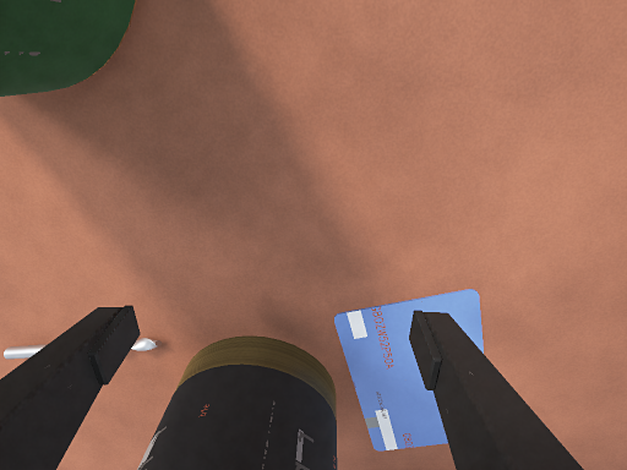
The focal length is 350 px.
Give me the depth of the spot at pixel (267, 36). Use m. Approximately 0.094 m.
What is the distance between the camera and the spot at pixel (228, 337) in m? The depth is 0.143 m.
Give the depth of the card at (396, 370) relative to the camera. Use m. Roughly 0.145 m from the viewpoint.
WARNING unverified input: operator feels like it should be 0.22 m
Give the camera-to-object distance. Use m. Looks like 0.145 m.
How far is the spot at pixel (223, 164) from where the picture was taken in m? Roughly 0.11 m.
